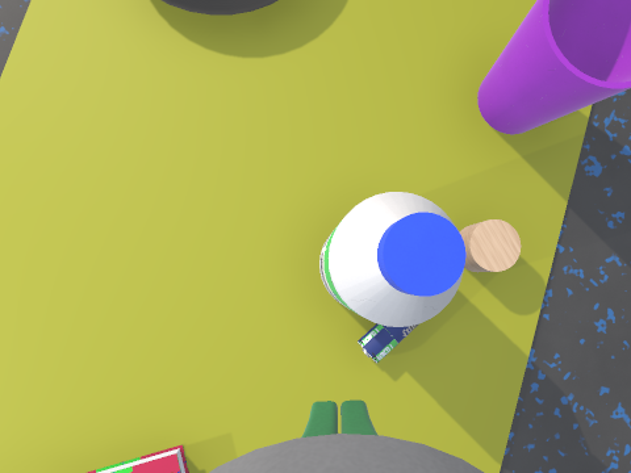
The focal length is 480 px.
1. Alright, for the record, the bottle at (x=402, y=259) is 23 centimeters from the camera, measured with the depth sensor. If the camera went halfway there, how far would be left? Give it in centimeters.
11.5 centimeters
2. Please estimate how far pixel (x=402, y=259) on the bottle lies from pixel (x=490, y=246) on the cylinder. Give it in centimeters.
19.4 centimeters
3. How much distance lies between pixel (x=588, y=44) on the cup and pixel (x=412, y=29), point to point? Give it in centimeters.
15.3 centimeters
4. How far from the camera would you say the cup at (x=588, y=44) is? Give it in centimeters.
37.4 centimeters
